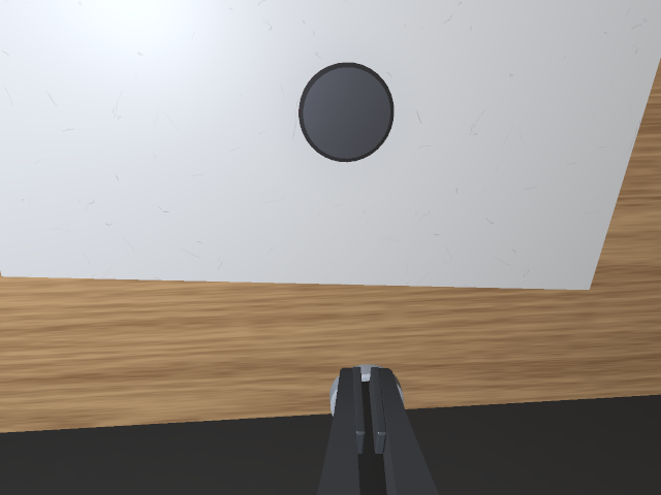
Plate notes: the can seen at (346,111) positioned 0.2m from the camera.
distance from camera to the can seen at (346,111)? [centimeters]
20cm
